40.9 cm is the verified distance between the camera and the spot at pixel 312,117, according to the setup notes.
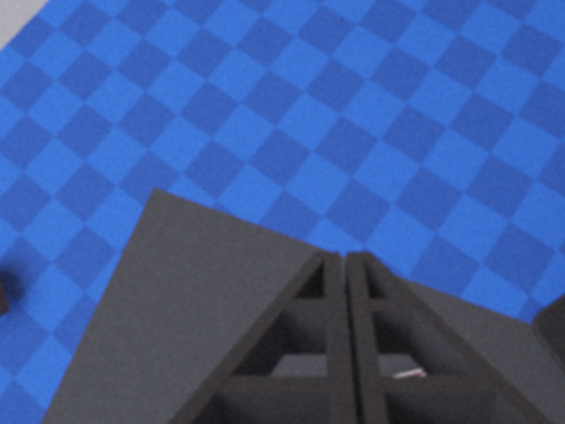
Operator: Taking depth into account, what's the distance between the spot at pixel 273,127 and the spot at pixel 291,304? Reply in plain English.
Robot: I get 34.4 cm.
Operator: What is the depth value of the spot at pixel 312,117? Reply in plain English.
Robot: That's given as 40.9 cm.
